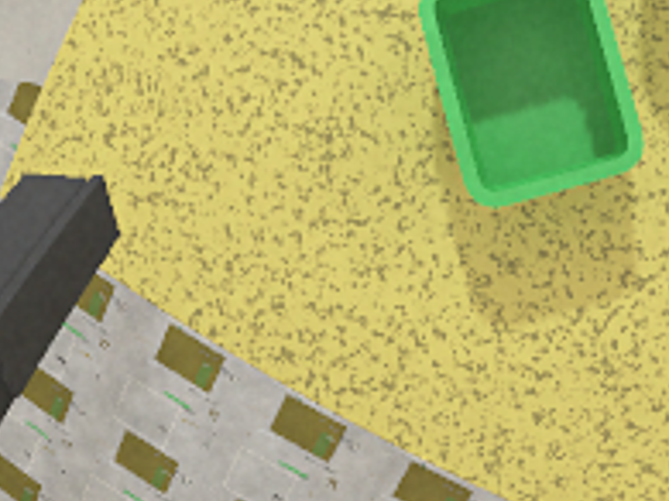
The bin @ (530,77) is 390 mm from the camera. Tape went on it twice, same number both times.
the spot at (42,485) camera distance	1513 mm
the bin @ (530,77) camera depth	390 mm
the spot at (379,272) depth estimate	426 mm
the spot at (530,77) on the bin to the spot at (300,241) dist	150 mm
